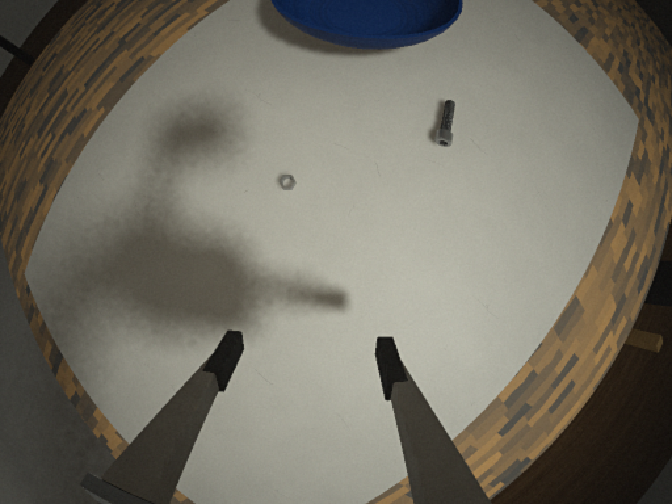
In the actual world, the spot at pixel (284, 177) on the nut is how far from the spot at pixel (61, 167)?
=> 268 millimeters
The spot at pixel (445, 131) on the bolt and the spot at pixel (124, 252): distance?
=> 260 millimeters
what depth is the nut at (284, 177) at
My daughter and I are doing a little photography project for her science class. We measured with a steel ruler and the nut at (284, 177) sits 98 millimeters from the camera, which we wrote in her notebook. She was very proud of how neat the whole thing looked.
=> 98 millimeters
